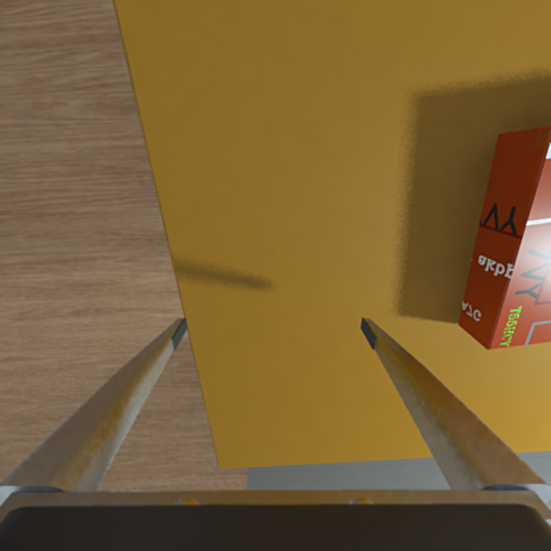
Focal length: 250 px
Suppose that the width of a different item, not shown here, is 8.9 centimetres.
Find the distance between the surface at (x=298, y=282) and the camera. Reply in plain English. The scene depth at the surface at (x=298, y=282) is 14.5 centimetres.
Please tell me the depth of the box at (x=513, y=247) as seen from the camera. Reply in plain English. The box at (x=513, y=247) sits 11.5 centimetres from the camera.
